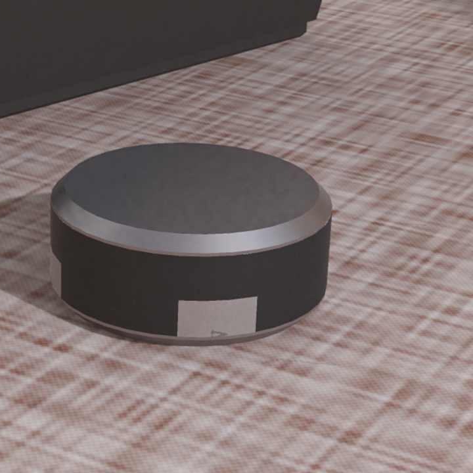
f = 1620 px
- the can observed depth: 451 mm
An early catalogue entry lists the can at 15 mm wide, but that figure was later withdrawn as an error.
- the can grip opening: 83 mm
